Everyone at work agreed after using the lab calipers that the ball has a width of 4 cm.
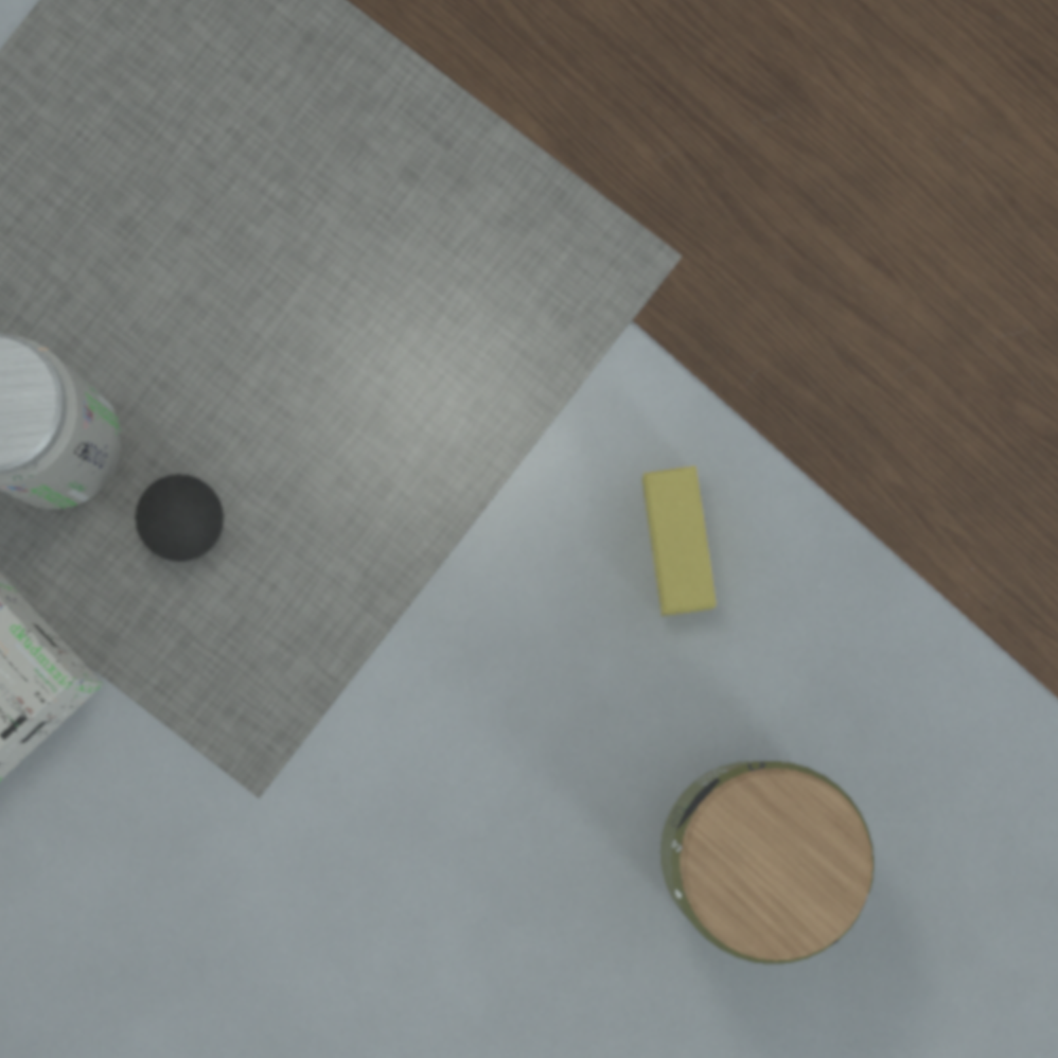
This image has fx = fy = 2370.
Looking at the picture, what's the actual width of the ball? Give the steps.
Physical size = 4.0 cm, as given
So the width is 4.0 cm.
